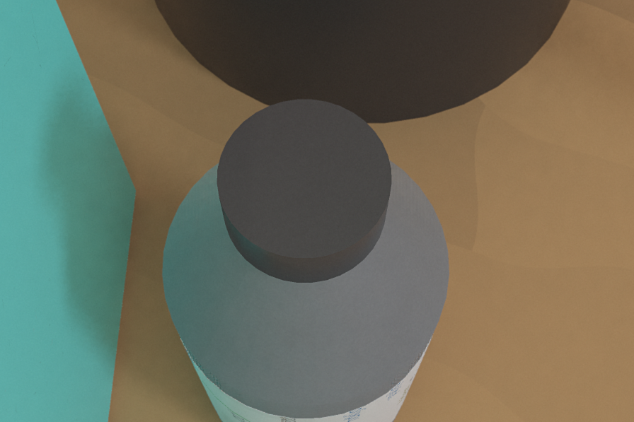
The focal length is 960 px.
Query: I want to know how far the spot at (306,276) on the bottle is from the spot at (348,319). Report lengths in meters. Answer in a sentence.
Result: A straight line from the spot at (306,276) on the bottle to the spot at (348,319) would be 0.02 meters long.
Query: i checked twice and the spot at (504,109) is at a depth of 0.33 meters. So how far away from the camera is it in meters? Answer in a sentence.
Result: The range from the camera to the spot at (504,109) is 0.33 meters.
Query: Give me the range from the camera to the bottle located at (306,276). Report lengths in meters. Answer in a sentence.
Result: The depth of the bottle located at (306,276) is 0.17 meters.
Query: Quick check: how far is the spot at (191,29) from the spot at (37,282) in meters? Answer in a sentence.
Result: A string stretched from the spot at (191,29) to the spot at (37,282) would measure 0.13 meters.
